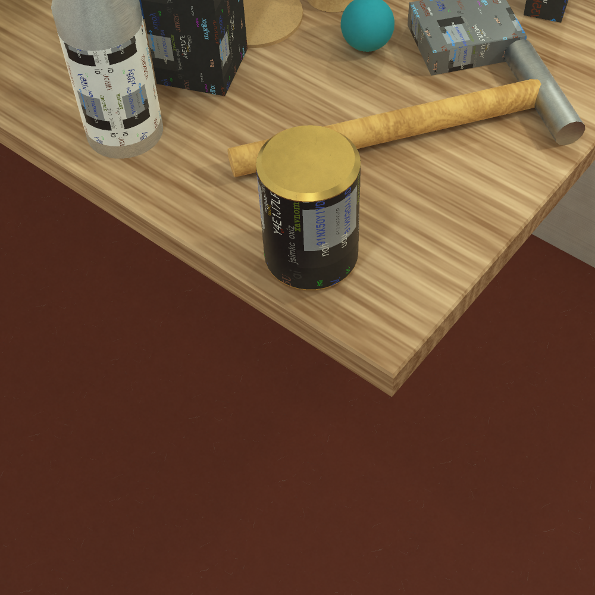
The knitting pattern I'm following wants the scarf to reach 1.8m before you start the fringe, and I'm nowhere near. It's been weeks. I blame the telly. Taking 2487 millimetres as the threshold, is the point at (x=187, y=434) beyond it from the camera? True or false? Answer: False
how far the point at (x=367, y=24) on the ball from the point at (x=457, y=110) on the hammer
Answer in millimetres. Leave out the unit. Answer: 121
